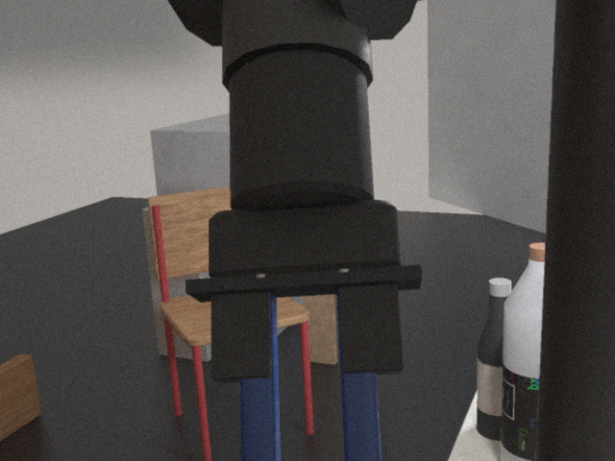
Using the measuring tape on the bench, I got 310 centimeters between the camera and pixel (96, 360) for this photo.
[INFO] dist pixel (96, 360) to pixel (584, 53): 292.9 centimeters
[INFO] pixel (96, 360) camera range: 310 centimeters
